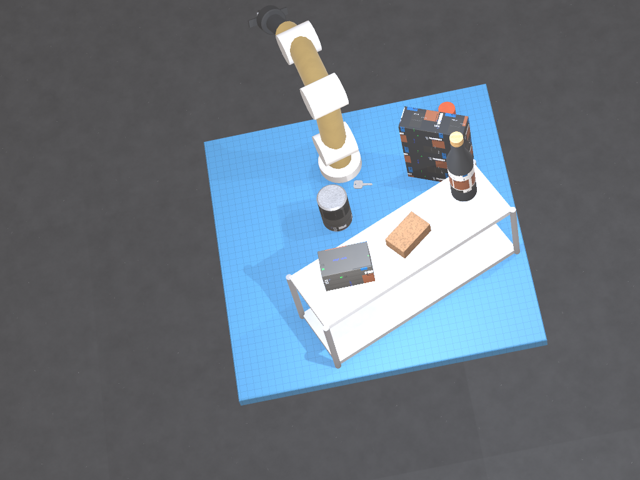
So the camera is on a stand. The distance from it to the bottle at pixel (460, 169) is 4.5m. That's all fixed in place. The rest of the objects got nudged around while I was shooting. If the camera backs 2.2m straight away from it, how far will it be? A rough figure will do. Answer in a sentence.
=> It works out to 6.7m.
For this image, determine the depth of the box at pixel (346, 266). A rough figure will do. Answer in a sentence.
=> The box at pixel (346, 266) has a depth from the camera of 4.5m.
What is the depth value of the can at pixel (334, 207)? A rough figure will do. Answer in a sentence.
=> Seen from the camera, the can at pixel (334, 207) lies at a depth of 4.8m.
